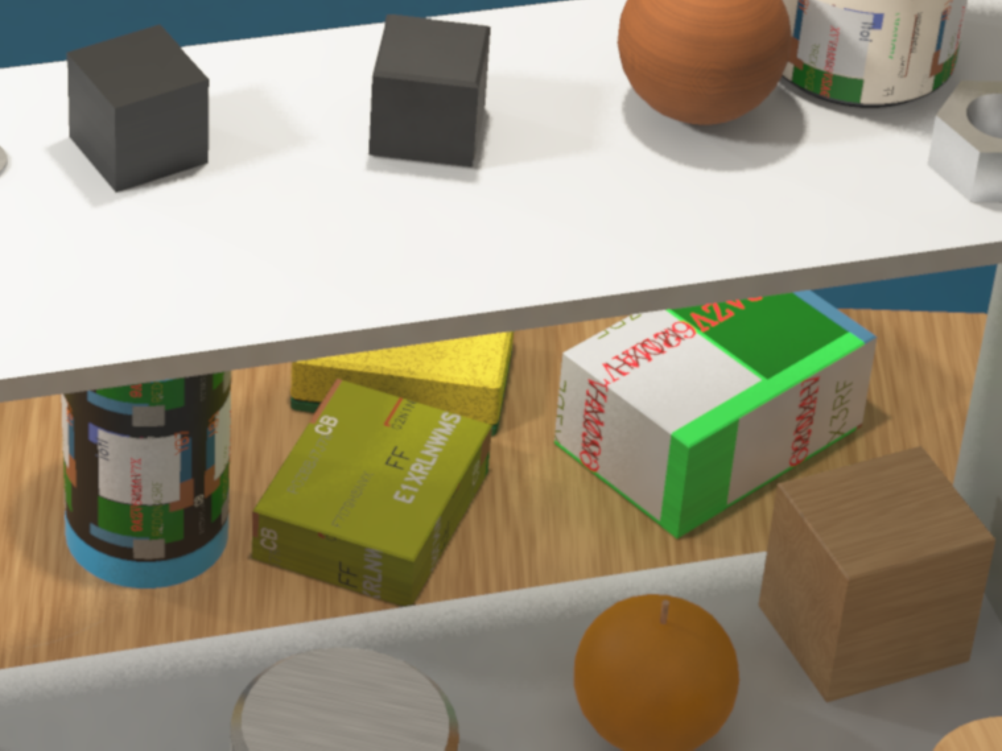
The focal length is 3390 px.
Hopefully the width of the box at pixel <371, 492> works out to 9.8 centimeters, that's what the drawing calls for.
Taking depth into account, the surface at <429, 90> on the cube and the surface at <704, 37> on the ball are 8.9 centimeters apart.
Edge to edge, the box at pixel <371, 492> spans 7.6 centimeters.
